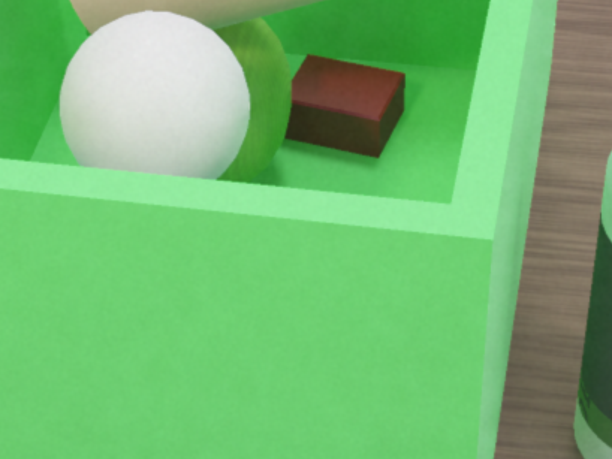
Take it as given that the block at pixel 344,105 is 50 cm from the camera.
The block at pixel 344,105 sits 50 cm from the camera.
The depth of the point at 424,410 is 32.5 cm.
